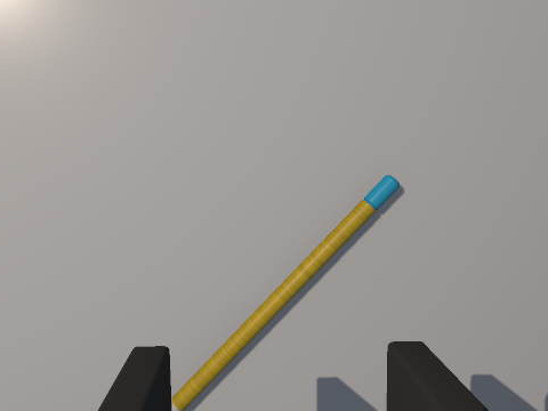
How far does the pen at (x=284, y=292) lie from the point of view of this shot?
19.1 centimetres.

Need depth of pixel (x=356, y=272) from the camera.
20 centimetres.

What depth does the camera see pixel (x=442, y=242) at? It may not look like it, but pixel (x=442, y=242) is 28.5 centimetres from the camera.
28.5 centimetres.

